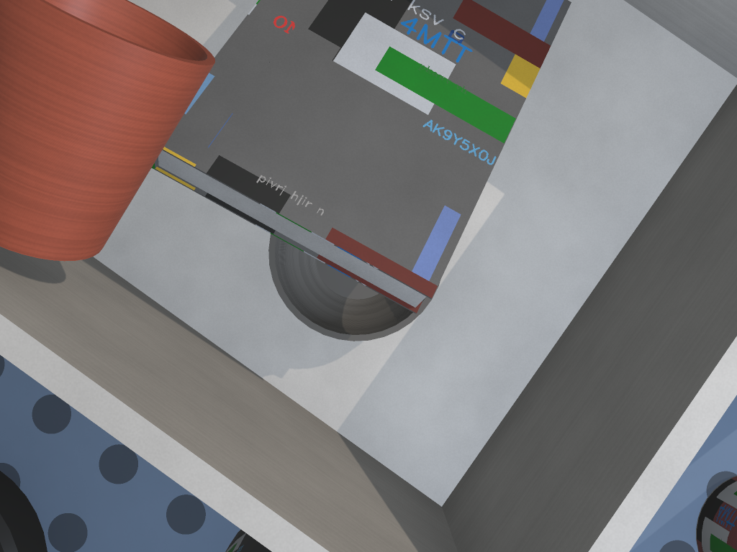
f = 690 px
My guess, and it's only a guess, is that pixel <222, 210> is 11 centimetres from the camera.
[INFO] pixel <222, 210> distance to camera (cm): 37.2
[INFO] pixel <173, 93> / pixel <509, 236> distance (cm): 20.5
